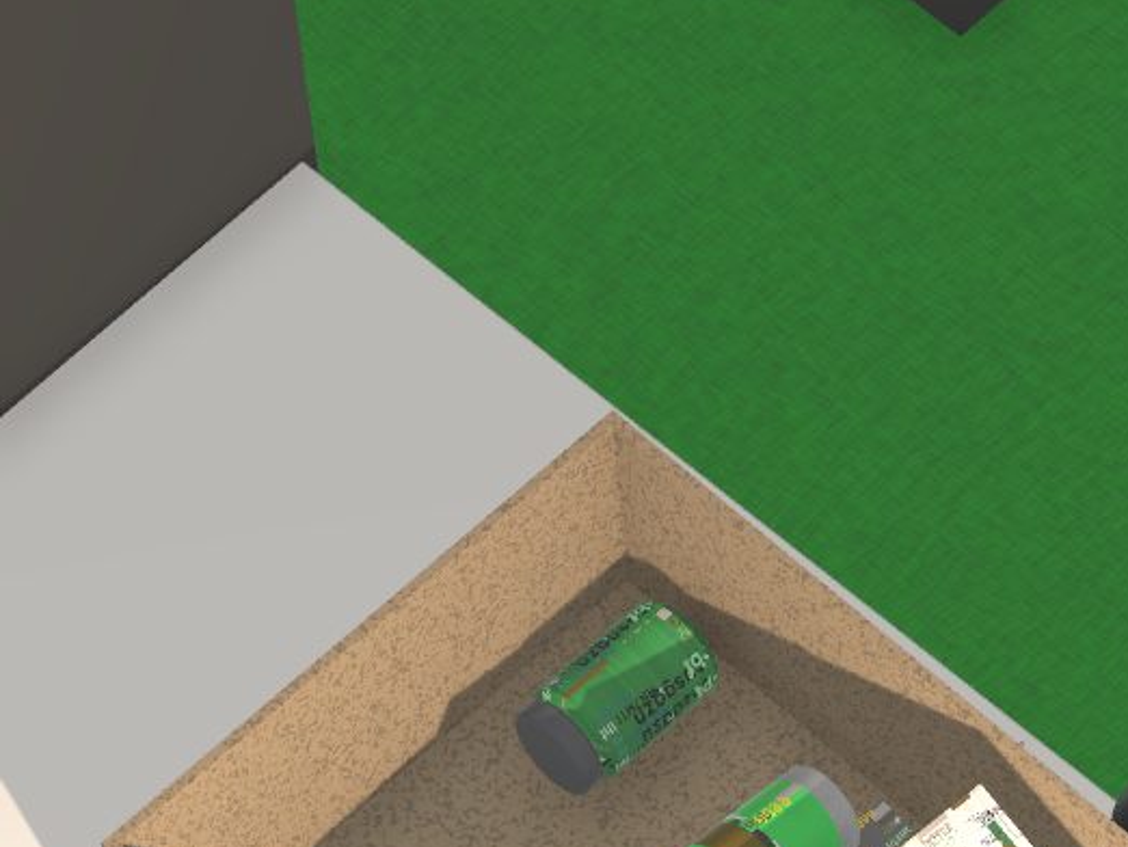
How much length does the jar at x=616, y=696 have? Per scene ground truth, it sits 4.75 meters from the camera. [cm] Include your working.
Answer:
Depth ≈ 475.0 cm, as given
Edge pixels: (539, 764), (696, 629)
Size in the image = √((696 - 539)² + (764 - 629)²) = 207 px
Focal length ≈ 8930 px
Physical size = depth × size in the image / focal length = 475.0 × 207 / 8930 = 11.0 cm
